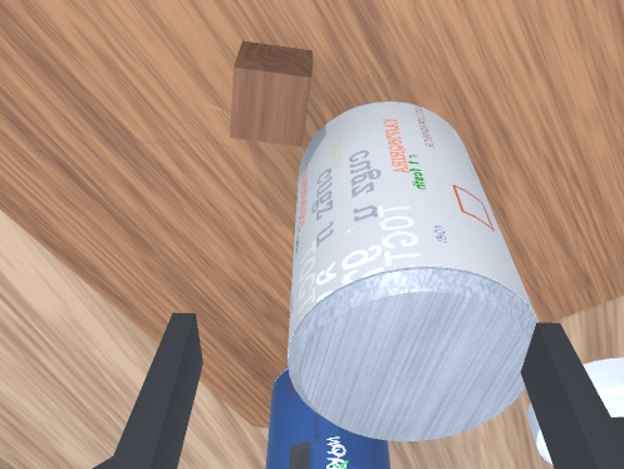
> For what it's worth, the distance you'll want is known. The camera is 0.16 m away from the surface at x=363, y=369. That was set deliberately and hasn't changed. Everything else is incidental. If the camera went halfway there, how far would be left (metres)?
0.08 m.
